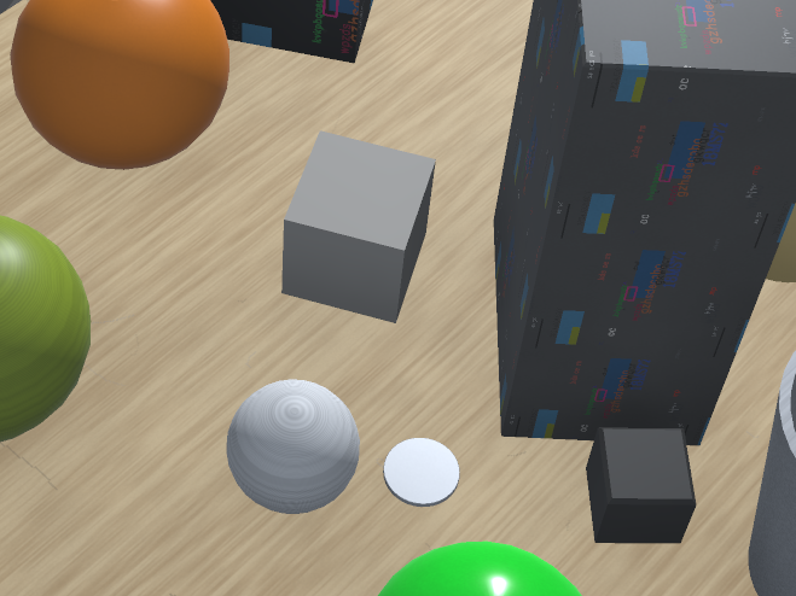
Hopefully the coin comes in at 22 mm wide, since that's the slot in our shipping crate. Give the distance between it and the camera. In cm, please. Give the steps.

Physical span ≈ 2.4 cm
Edges: (383, 472), (459, 472)
Apparent span = 459 − 383 = 76 px
Focal length ≈ 1730 px
Depth = focal length × physical span / apparent span = 1730 × 2.4 / 76 = 54.6 cm
